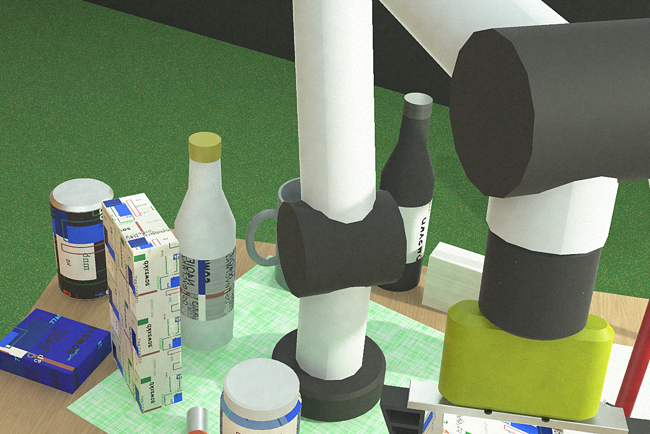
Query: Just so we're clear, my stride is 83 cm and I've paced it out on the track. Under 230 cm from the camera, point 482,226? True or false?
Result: false
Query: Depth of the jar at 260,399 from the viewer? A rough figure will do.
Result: 71 cm
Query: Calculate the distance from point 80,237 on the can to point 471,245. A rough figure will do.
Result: 196 cm
